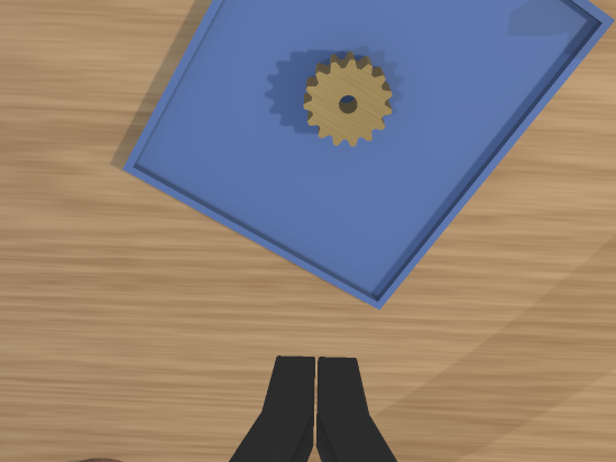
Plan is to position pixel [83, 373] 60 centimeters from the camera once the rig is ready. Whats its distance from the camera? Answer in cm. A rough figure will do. Close to 52 centimeters.
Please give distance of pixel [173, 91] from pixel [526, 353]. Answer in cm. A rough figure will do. Roughly 33 centimeters in a straight line.
